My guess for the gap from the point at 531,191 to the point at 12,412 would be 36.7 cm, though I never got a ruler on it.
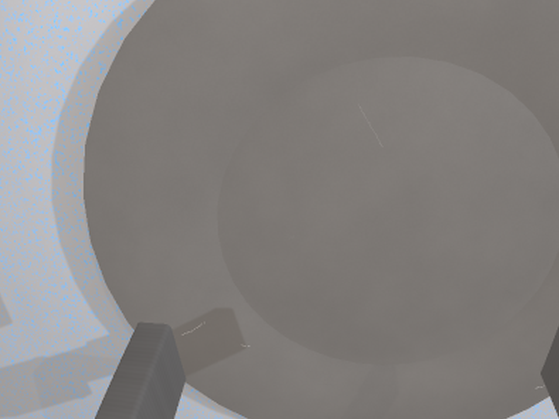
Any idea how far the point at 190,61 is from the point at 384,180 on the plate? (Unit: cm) 8.3
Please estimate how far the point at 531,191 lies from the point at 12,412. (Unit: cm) 38.4
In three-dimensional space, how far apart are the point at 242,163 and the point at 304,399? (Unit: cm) 12.8
